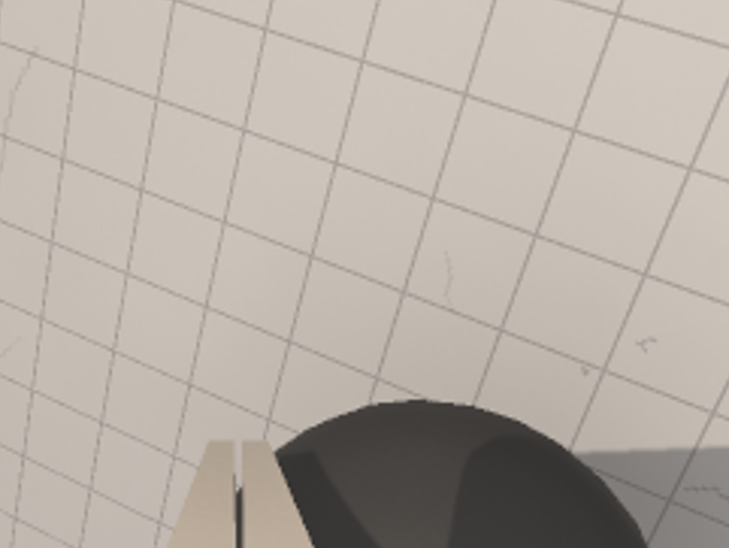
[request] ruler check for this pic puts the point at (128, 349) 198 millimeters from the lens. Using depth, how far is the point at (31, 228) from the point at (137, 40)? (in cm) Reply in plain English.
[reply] In the real scene, the point at (31, 228) and the point at (137, 40) are separated by 4.3 cm, point to point.
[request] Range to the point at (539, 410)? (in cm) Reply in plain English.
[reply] The distance from the camera to the point at (539, 410) is 17.4 cm.
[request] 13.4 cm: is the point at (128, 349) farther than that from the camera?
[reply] yes
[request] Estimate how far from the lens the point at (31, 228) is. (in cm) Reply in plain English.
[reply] The point at (31, 228) is at a depth of 19.7 cm.
